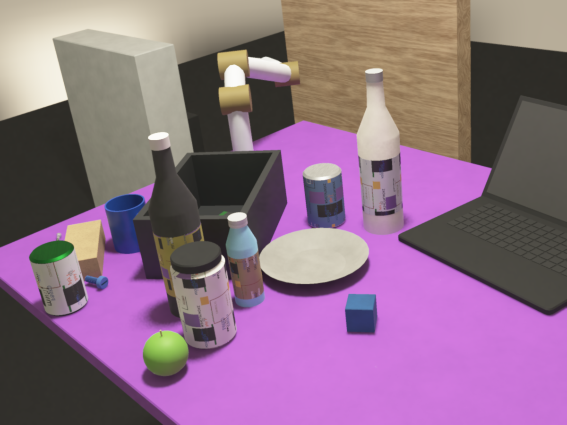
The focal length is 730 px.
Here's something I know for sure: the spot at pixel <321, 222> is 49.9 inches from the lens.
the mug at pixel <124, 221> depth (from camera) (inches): 49.3
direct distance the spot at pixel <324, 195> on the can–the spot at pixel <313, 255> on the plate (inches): 4.4
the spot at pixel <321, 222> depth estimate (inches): 49.9
